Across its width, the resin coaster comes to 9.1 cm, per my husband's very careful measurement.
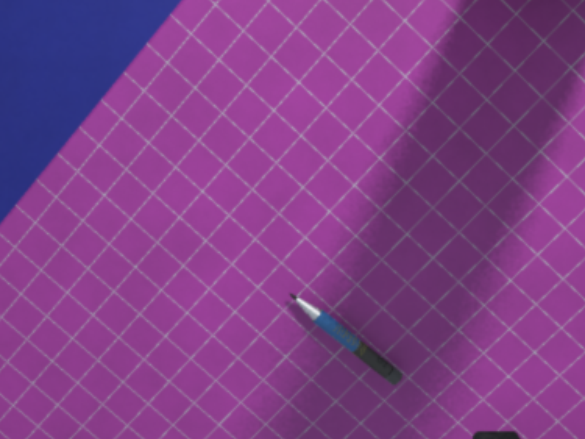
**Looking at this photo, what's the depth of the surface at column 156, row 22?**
Roughly 103.8 cm.

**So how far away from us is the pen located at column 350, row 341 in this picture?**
Maybe 38.8 cm.

